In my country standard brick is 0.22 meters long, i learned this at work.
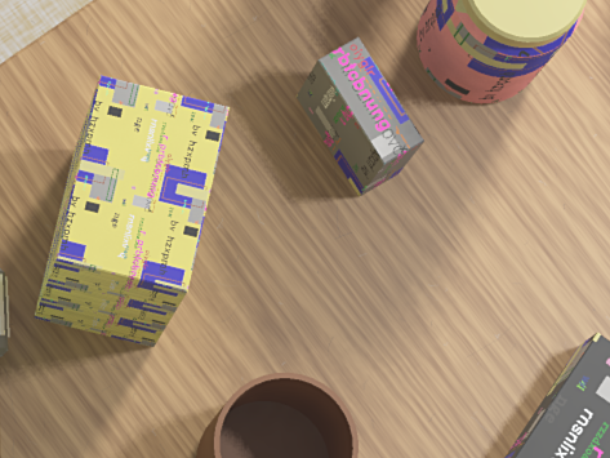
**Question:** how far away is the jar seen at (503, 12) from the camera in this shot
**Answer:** 1.64 meters

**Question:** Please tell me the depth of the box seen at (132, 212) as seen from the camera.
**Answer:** 1.55 meters

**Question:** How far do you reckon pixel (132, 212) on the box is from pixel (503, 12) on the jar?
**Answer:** 0.24 meters

